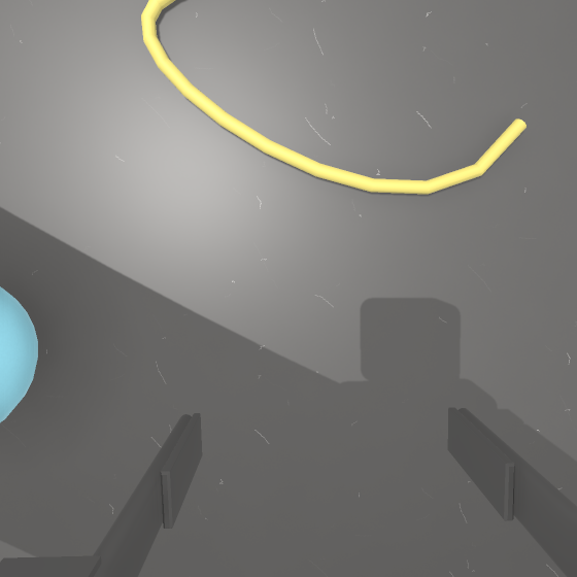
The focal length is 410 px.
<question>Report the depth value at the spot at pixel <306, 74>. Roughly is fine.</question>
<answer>about 7 in</answer>
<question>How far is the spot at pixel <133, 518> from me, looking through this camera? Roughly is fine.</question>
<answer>about 3 in</answer>
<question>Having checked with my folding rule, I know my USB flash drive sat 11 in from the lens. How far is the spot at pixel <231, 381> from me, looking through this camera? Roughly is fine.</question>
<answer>about 7 in</answer>
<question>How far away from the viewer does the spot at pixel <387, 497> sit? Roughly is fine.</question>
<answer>about 8 in</answer>
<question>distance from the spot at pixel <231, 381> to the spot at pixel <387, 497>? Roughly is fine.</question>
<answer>about 4 in</answer>
